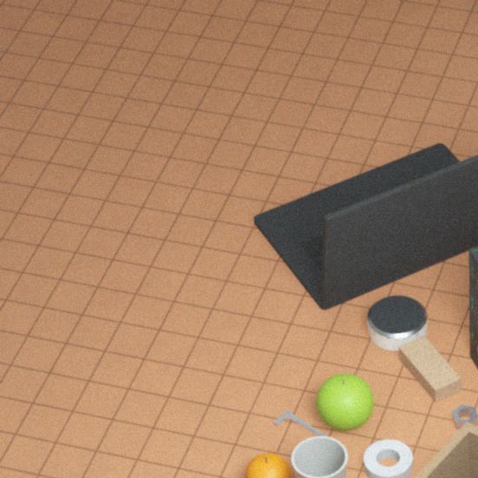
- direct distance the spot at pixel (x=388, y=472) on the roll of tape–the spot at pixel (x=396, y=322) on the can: 0.26 m.
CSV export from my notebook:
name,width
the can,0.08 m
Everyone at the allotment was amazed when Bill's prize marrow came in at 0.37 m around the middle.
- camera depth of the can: 2.73 m.
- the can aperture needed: 0.08 m.
